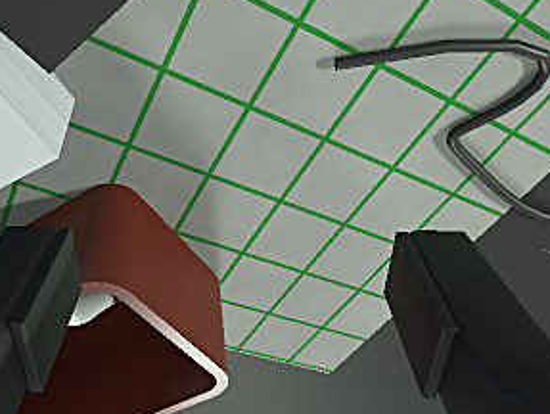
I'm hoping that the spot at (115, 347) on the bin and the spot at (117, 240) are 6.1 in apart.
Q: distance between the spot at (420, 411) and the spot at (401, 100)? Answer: 11.6 in
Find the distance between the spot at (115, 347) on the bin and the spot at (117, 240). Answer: 4.8 in
